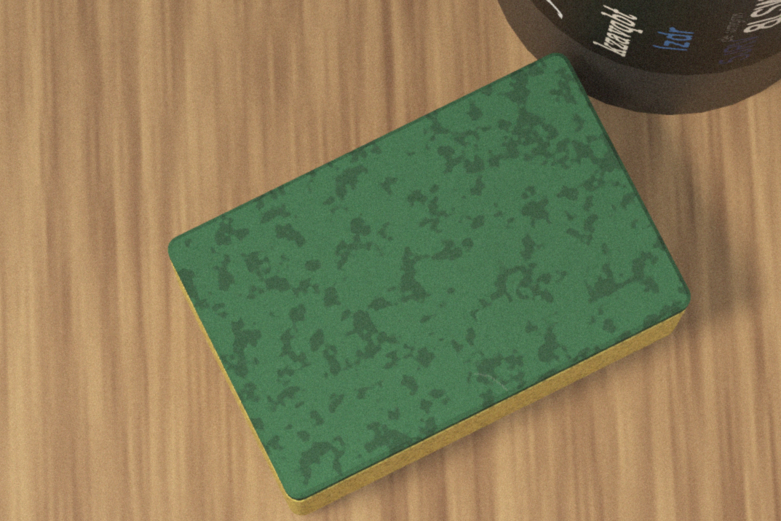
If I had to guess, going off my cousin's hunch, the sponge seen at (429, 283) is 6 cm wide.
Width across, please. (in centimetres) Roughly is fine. 7
